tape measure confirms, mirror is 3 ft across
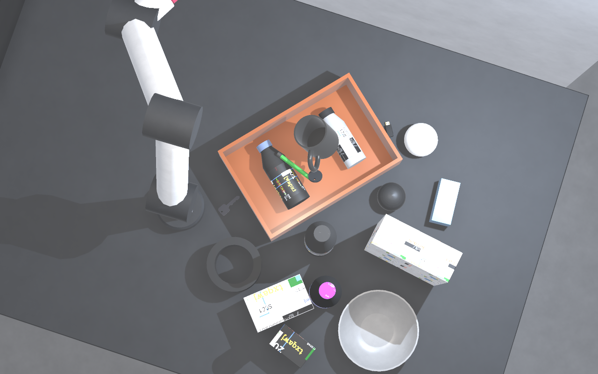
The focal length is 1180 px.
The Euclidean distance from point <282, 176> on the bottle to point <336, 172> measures 0.4 ft.
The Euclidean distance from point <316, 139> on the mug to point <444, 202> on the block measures 0.9 ft.
